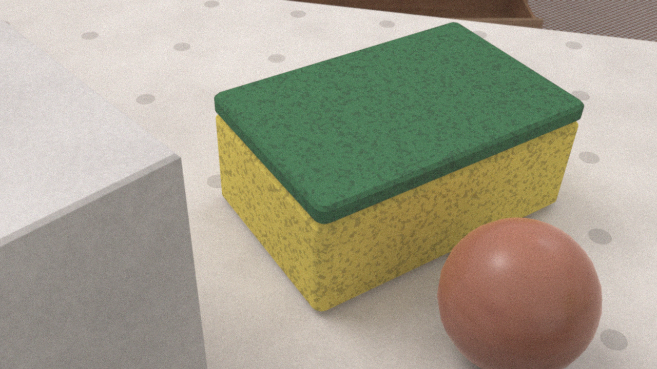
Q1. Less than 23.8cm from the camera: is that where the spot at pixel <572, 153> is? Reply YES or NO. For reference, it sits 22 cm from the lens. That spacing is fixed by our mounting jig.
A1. YES

